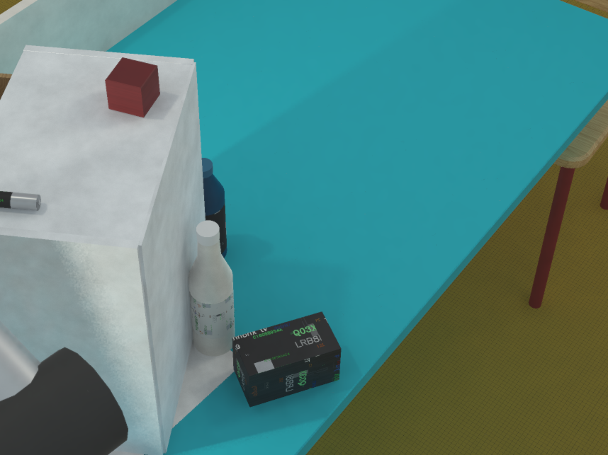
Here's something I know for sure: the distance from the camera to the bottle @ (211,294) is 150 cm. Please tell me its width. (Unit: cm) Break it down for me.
Depth = 150.0 cm (your figure)
Edges: (189, 289), (232, 287)
Apparent size = √((232 − 189)² + (289 − 287)²) = 43 px
Focal length ≈ 1150 px
Real size = depth × apparent size / focal length = 150.0 × 43 / 1150 = 5.6 cm
